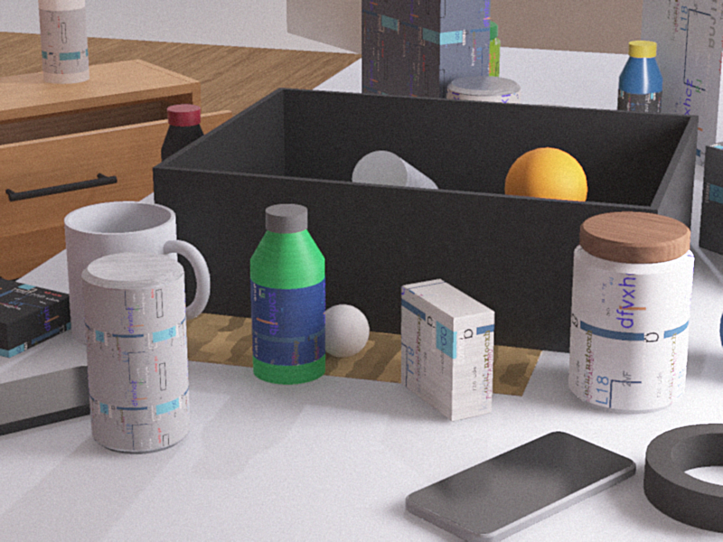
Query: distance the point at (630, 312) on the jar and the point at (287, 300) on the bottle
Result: About 24.2 centimetres.
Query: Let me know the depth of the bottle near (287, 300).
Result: Around 113.6 centimetres.
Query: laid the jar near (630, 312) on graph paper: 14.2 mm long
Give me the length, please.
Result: I think there's been a mix-up: it looks like 14.2 centimetres, not 14.2 mm.
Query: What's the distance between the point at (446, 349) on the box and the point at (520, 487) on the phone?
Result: Around 13.3 centimetres.
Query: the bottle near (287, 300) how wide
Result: Just about 5.3 centimetres.
